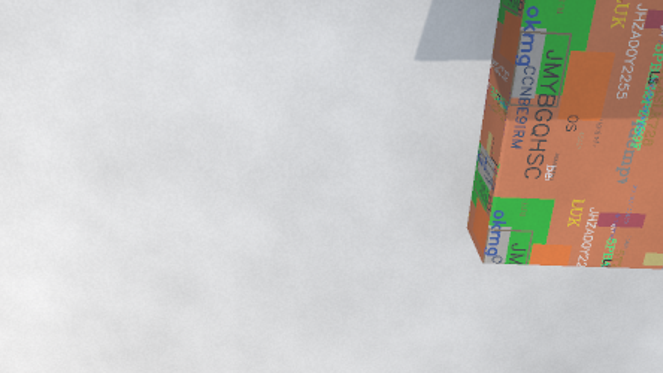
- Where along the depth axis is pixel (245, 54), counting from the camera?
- approx. 7.4 in
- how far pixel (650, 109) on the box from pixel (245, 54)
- approx. 4.3 in
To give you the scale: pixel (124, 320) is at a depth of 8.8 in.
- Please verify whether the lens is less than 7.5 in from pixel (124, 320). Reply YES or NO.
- NO
